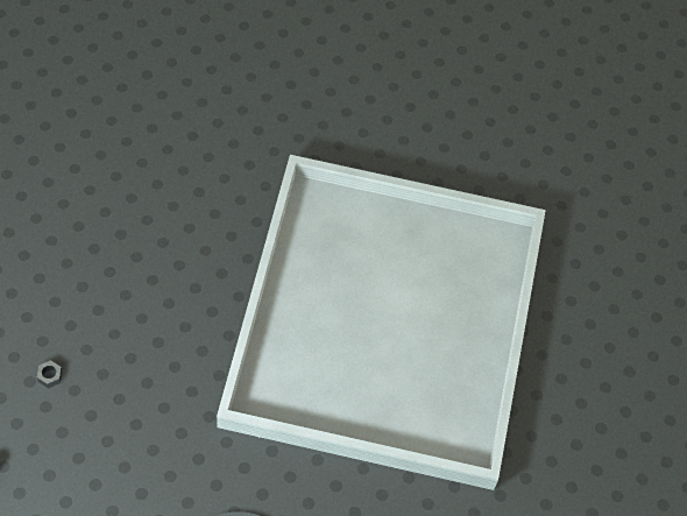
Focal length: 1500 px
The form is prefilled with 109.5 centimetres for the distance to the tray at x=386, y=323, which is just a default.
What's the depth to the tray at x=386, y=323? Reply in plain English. 111.7 centimetres.
